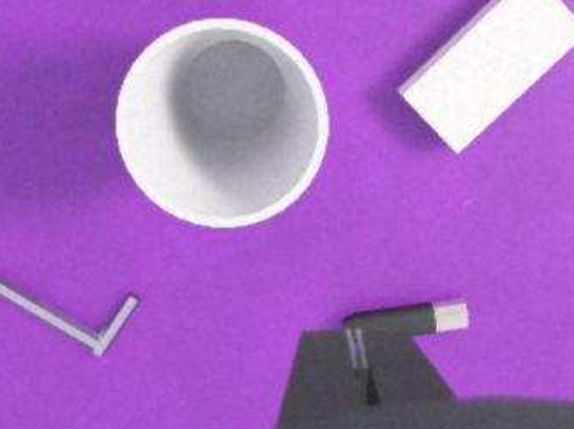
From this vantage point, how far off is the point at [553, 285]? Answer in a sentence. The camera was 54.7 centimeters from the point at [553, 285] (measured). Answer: That's given as 54.7 centimeters.
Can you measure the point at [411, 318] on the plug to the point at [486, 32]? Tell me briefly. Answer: Straight line: 16.9 centimeters.
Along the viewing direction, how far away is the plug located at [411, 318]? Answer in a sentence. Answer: That's 53.5 centimeters.
